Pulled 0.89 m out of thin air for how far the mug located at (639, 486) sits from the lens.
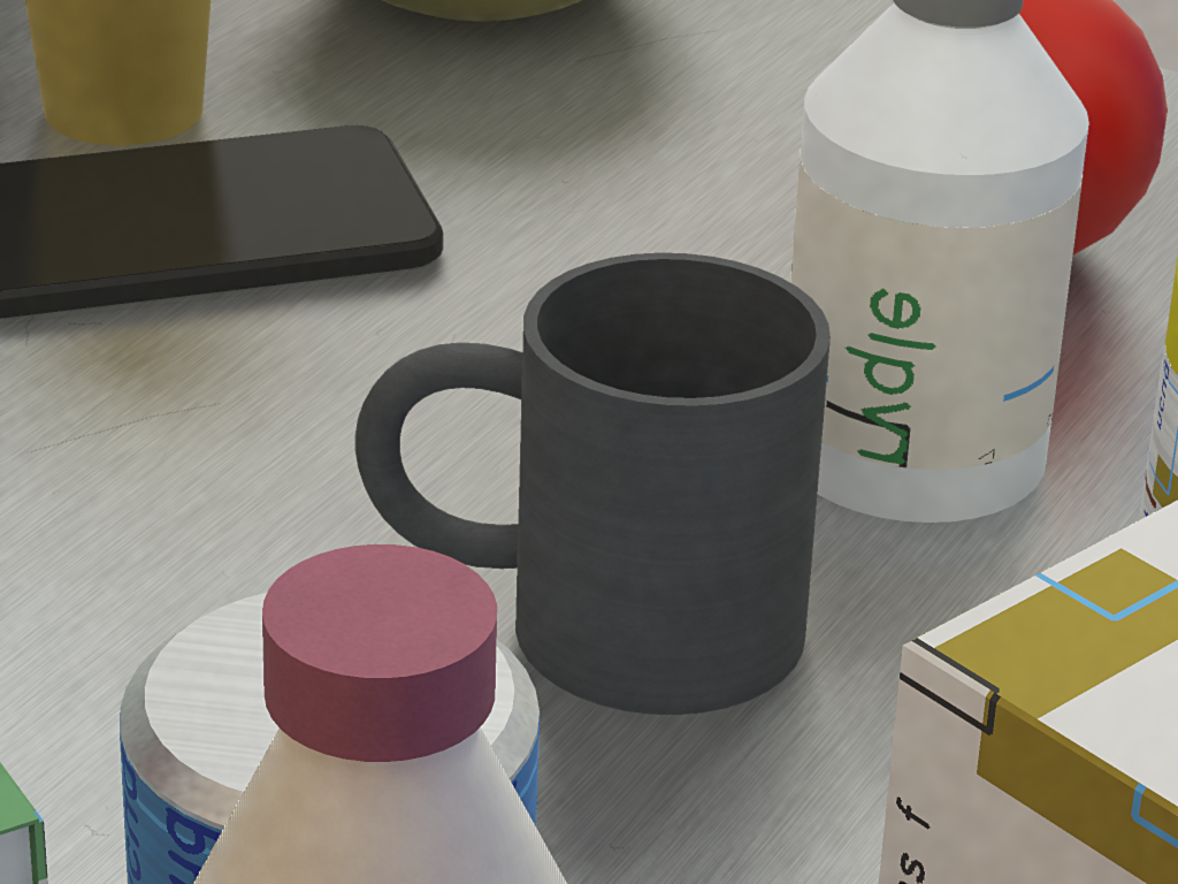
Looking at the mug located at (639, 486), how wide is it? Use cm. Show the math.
Distance from the camera: about 71.7 cm
Opposite edges: (357, 458), (815, 496)
Size in the image = sqrt((815 - 357)^2 + (496 - 458)^2) = 460 px
Focal length: about 3280 px
Real size = distance from the camera * size in the image / focal length = 71.7 * 460 / 3280 = 10.1 cm
